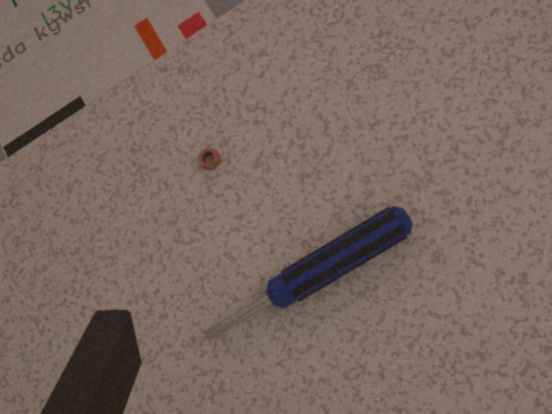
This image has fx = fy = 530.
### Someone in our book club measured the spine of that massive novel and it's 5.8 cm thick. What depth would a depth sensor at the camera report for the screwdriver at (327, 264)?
22.9 cm

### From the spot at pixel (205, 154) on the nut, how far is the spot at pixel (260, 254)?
5.8 cm

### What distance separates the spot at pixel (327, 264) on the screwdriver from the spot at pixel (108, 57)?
17 cm

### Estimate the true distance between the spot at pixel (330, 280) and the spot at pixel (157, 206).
9.8 cm

